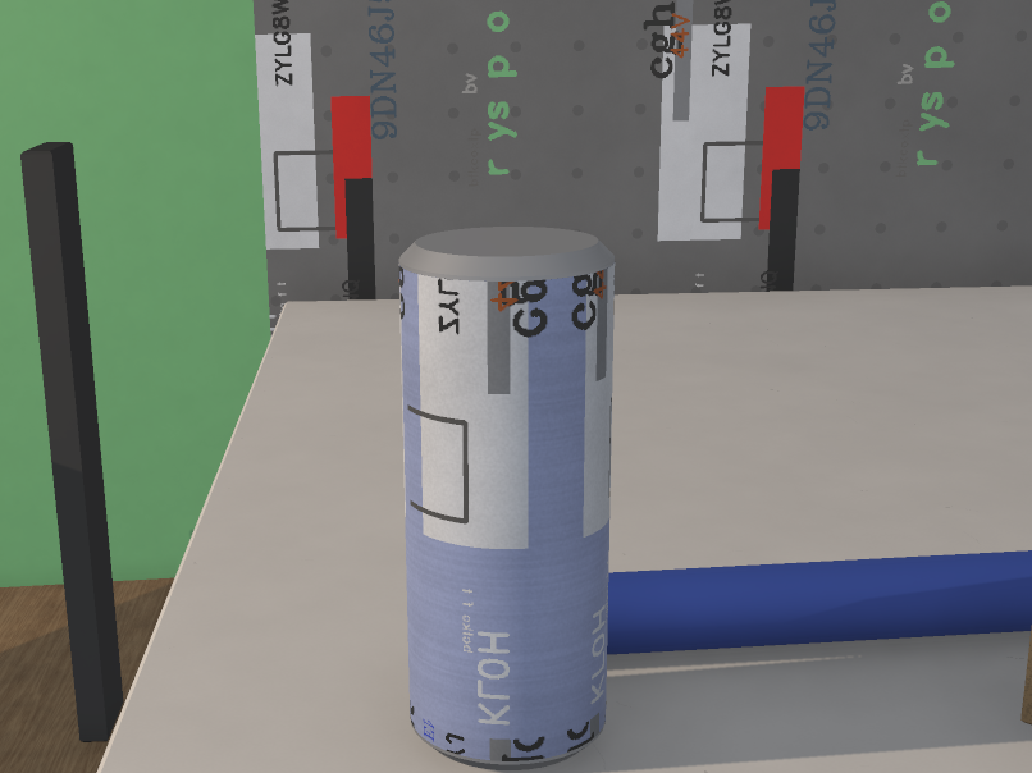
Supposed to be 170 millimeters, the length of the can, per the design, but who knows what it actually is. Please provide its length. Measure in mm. 138
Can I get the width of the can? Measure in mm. 51
